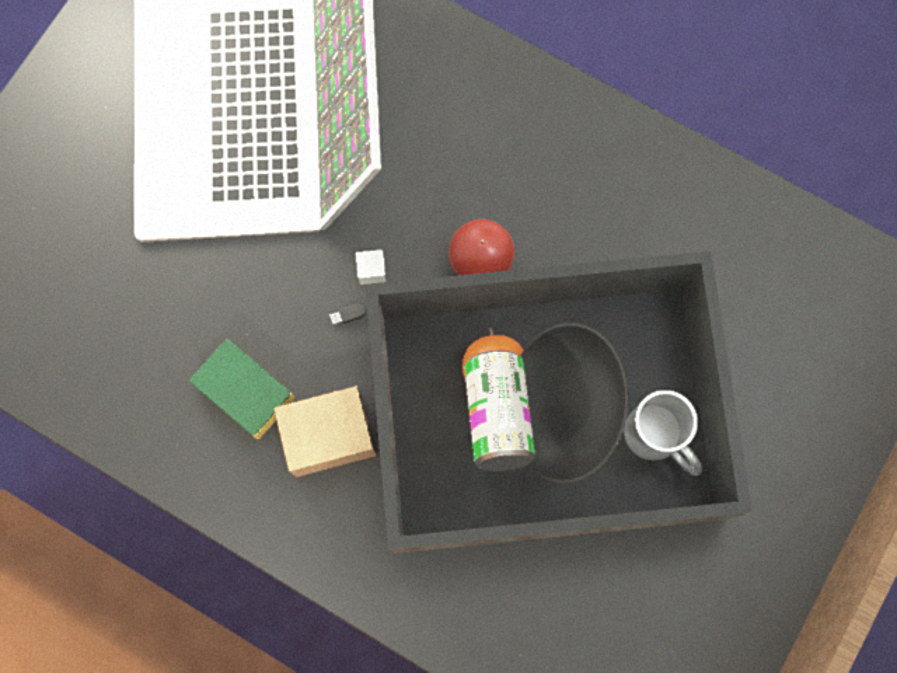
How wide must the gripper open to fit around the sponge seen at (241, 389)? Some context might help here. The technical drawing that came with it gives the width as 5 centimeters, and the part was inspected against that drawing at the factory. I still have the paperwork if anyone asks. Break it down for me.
Physical size = 5.0 cm (as stated)
There's nothing to calculate: the width is 5.0 cm.
